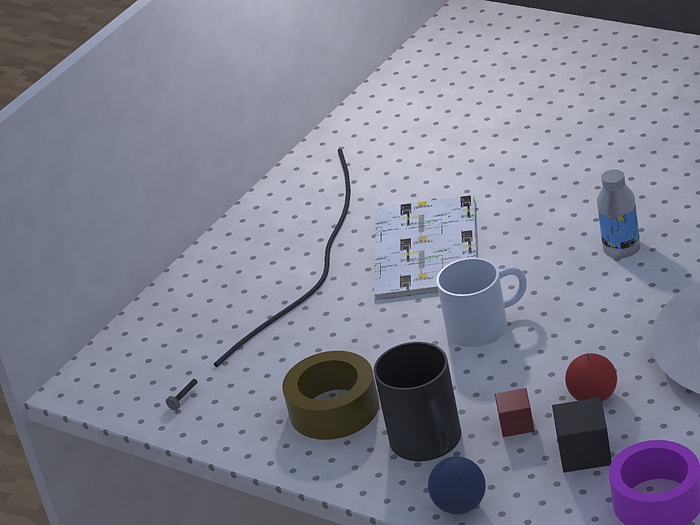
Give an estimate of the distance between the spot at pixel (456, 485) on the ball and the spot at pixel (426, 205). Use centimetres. 64 centimetres
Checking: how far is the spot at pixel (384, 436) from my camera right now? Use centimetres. 255 centimetres
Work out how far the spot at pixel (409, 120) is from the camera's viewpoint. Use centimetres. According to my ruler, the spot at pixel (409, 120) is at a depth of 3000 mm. 300 centimetres
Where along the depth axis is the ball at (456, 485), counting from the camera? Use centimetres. 228 centimetres
